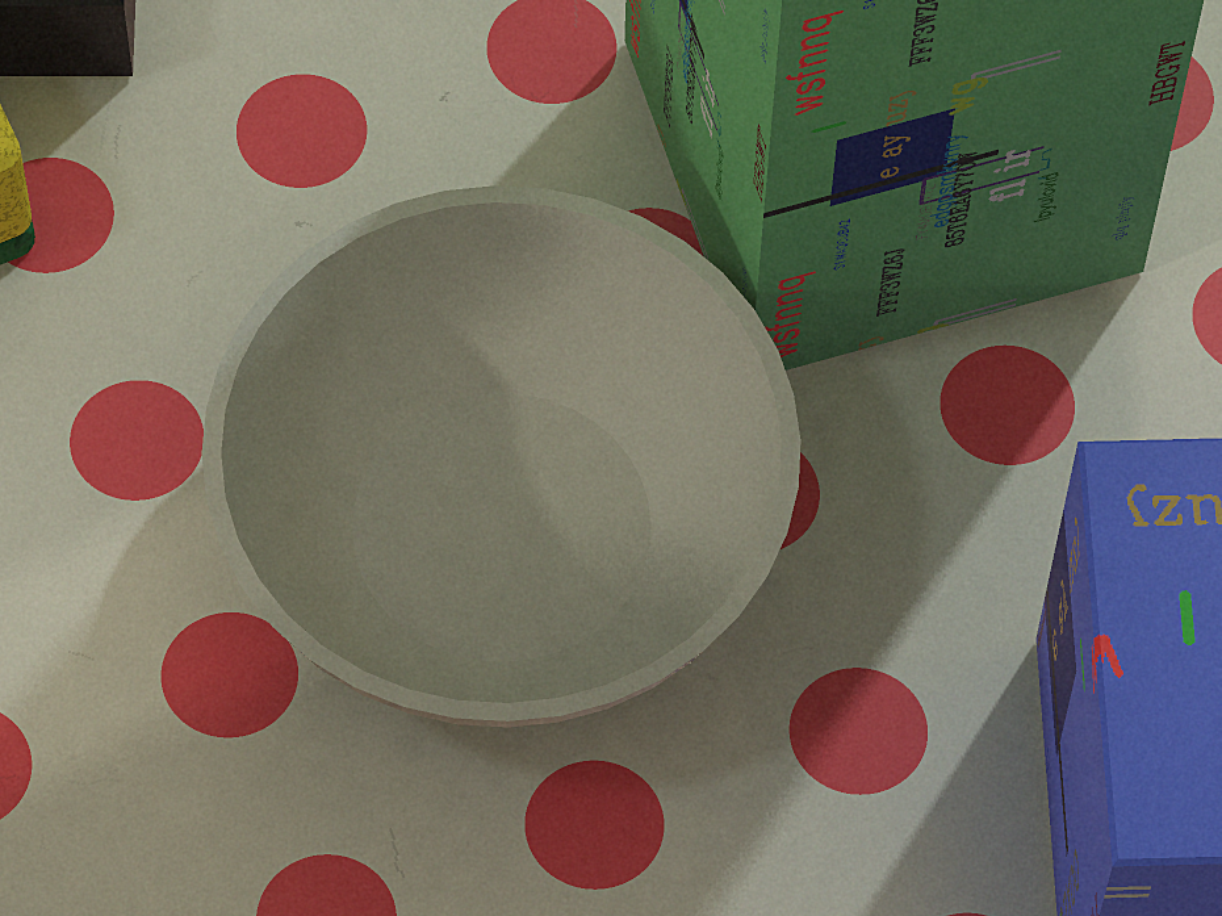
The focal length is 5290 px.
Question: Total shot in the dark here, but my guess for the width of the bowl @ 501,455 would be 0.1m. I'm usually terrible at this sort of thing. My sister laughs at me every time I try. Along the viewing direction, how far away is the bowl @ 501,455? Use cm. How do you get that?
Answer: Physical size ≈ 9.2 cm
Edge pixels: (302, 652), (700, 254)
Apparent size = √((700 − 302)² + (652 − 254)²) = 563 px
Depth = focal length × physical size ÷ apparent size = 5290 × 9.2 ÷ 563 = 86.4 cm
